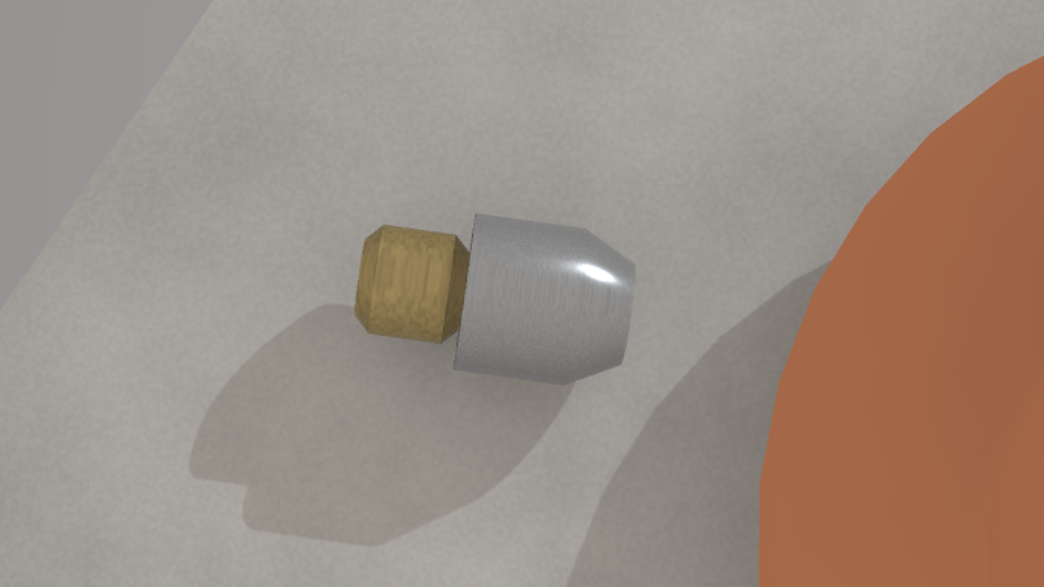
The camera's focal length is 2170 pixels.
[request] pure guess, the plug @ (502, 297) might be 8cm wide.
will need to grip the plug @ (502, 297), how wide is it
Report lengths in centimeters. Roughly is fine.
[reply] 2cm
